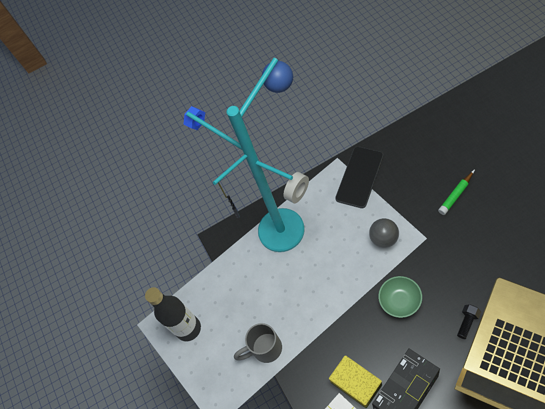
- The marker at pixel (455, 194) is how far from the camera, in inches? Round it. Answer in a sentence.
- It's roughly 57in from the lens.
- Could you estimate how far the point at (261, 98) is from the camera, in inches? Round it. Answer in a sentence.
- It's roughly 99in from the lens.
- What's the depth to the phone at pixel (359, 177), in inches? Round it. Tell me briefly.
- 60in.
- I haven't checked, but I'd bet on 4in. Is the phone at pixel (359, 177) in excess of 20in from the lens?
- yes
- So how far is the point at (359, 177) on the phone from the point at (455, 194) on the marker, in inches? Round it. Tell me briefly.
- About 9in.
